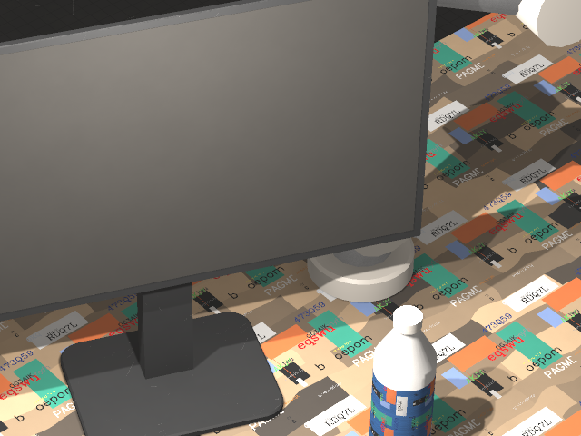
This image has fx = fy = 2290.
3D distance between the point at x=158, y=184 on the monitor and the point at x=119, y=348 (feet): 1
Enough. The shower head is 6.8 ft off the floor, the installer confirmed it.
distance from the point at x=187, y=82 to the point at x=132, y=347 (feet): 1.4
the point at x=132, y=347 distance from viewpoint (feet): 8.4
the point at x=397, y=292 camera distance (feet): 8.6
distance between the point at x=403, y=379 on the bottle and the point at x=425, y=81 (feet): 1
